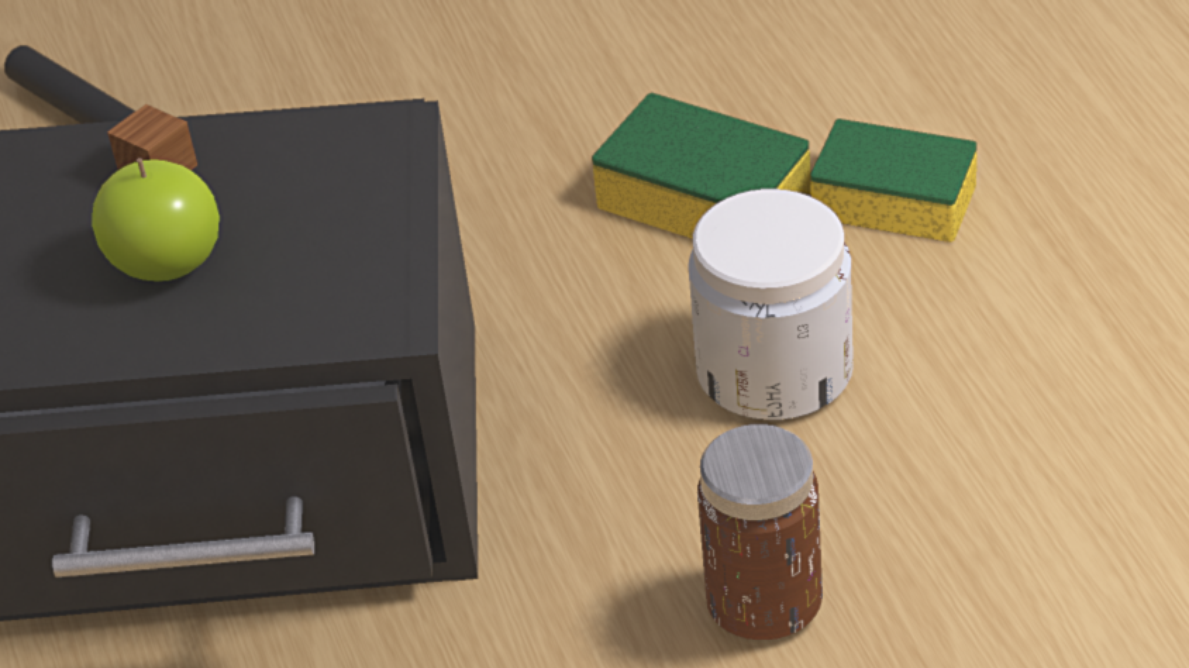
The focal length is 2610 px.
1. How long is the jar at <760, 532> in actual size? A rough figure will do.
0.1 metres
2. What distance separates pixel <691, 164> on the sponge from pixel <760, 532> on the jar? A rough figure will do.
0.4 metres
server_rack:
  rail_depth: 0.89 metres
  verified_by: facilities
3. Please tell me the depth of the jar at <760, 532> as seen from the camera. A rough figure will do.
1.3 metres
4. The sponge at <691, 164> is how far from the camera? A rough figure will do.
1.6 metres
